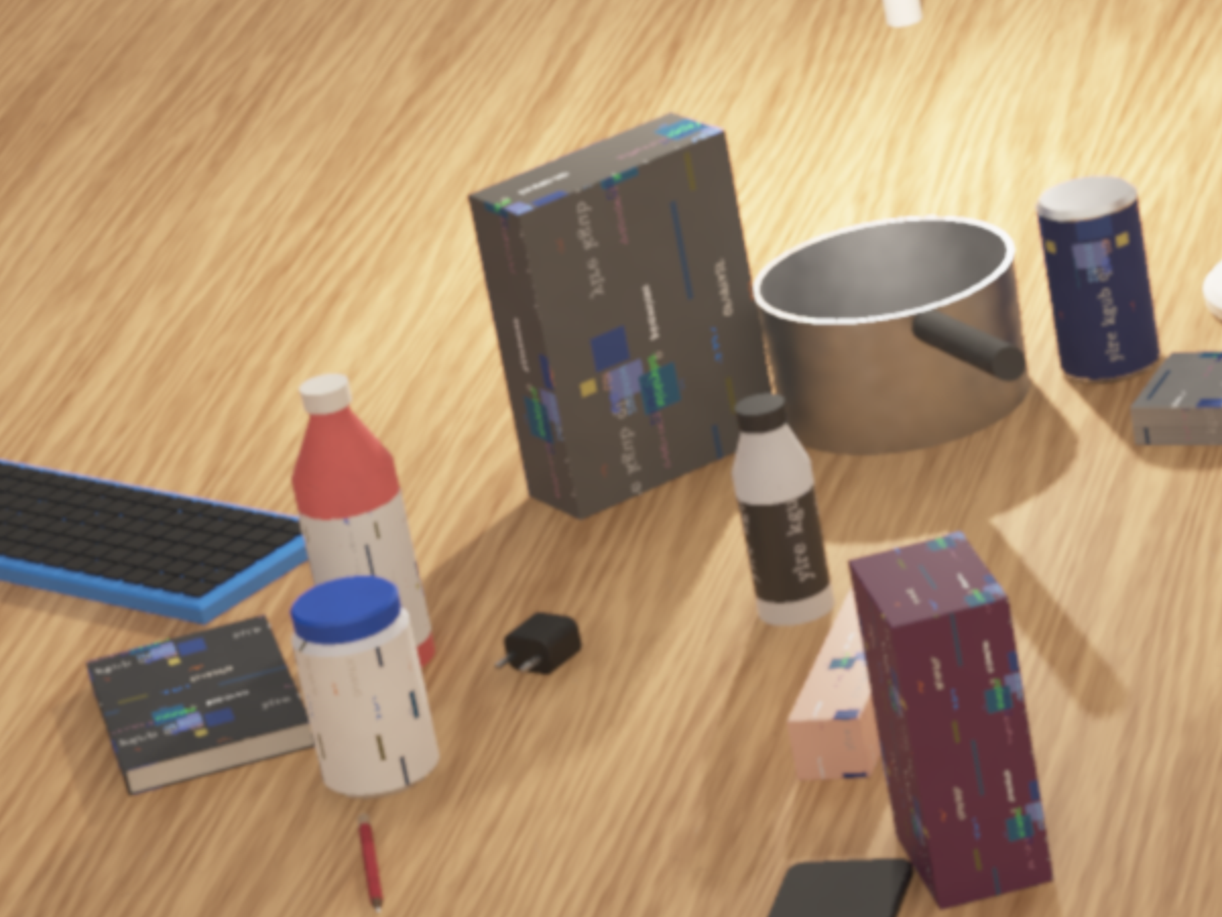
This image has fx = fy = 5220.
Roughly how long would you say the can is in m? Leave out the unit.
0.13
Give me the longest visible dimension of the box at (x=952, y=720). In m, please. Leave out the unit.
0.19
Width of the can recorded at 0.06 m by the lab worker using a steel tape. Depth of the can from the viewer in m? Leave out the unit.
3.12
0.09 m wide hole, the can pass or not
Yes
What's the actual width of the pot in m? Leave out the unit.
0.15
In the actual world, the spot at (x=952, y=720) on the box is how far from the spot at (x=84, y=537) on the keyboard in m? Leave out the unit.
0.81
